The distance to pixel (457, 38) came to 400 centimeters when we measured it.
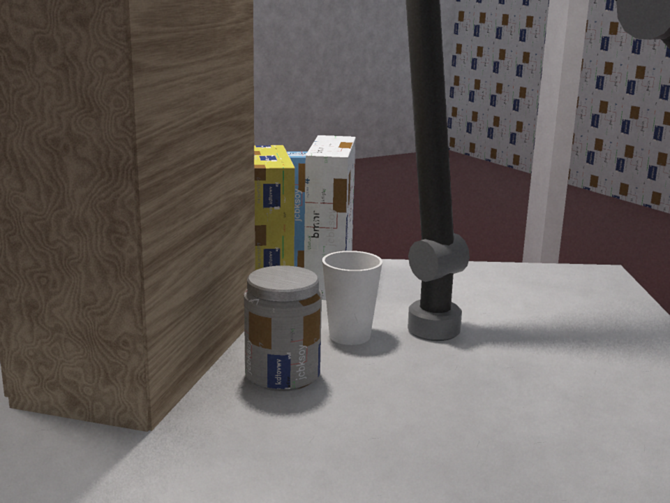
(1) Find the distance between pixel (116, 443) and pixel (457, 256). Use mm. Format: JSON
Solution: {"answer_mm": 362}
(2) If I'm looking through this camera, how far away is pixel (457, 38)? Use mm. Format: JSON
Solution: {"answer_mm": 4000}
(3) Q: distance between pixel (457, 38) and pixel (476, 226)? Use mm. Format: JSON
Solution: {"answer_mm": 1471}
